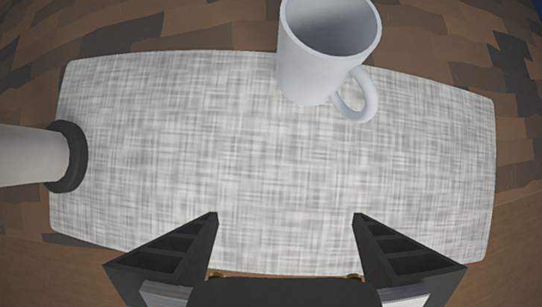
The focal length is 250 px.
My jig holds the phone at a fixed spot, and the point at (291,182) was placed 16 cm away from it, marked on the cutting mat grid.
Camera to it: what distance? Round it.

16 cm

